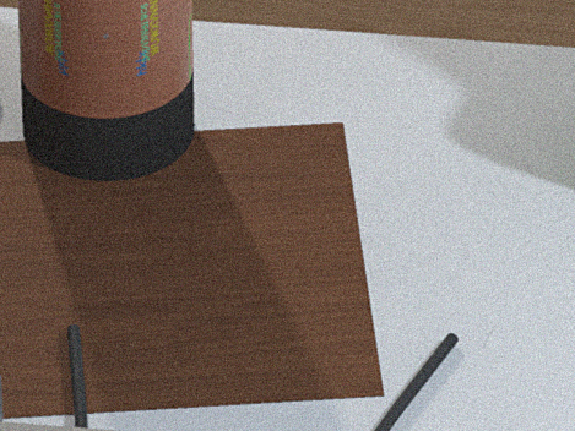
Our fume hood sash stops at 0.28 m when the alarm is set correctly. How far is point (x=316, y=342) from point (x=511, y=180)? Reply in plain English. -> Roughly 0.16 m in a straight line.
